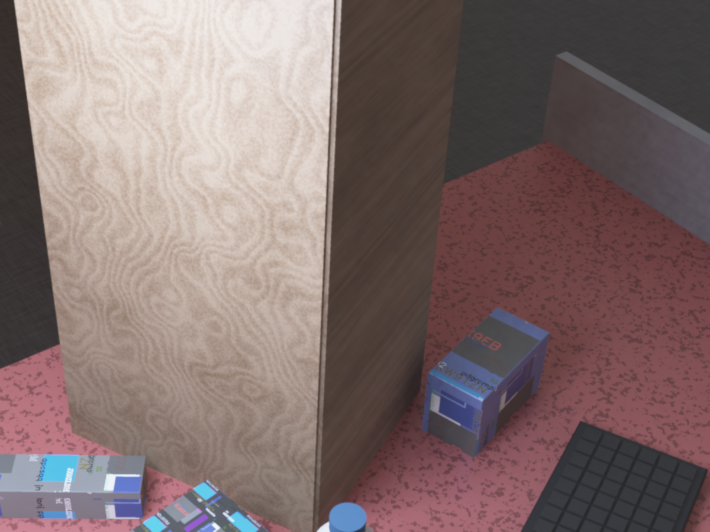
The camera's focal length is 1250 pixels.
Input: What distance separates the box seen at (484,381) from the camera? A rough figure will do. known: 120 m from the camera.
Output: About 118 centimeters, going by the photo. Is 120 m a typo?
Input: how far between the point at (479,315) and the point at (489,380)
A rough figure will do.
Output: I'd say 20 centimeters.
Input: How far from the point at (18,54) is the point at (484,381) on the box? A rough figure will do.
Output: Estimated: 215 centimeters.
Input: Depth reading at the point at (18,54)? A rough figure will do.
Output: Roughly 301 centimeters from the viewpoint.
